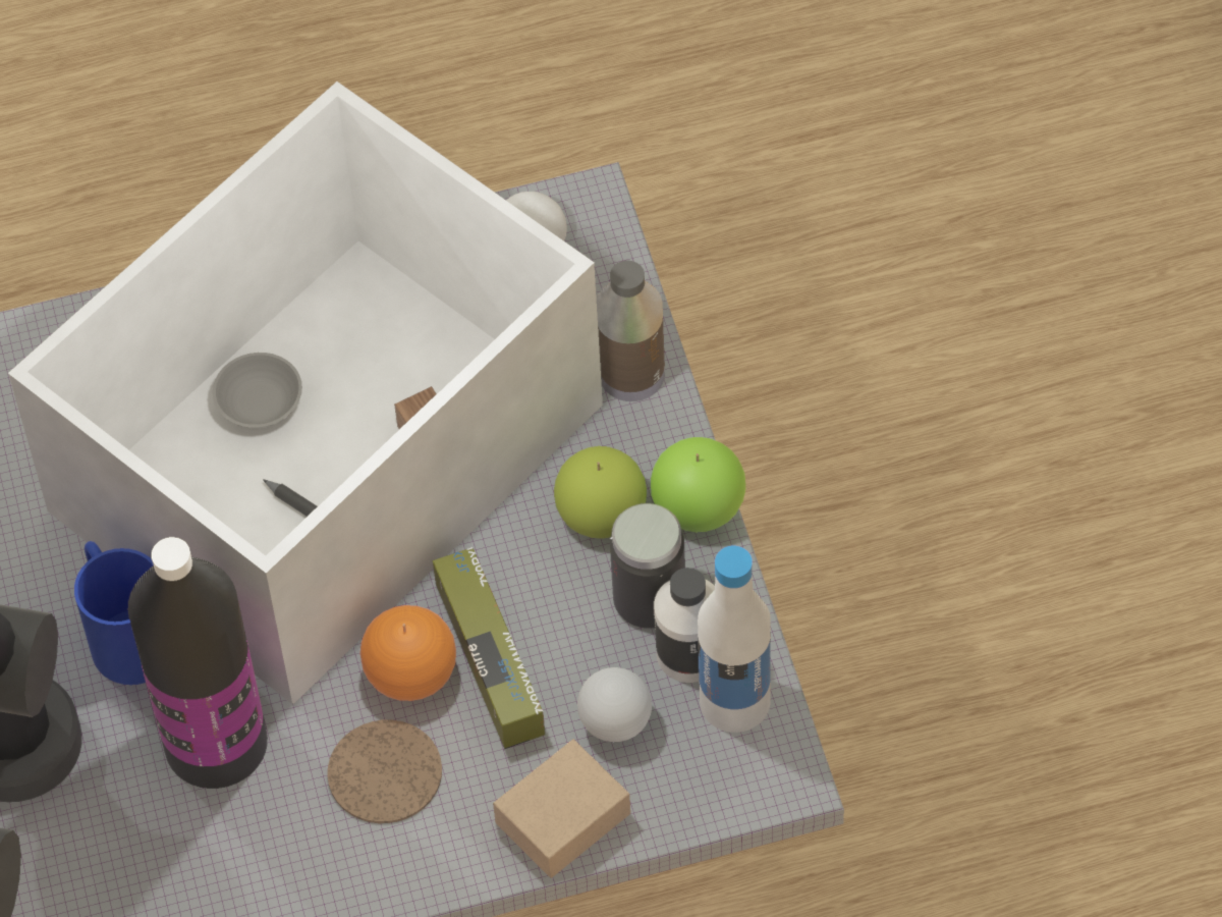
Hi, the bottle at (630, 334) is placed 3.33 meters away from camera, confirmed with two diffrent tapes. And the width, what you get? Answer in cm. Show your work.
Depth ~ 333.0 cm (as stated)
Edges: (598, 333), (663, 329)
Size in the image = sqrt((663 - 598)**2 + (333 - 329)**2) = 65 px
Focal length ~ 4020 px
Actual size = depth * size in the image / focal length = 333.0 * 65 / 4020 = 5.4 cm
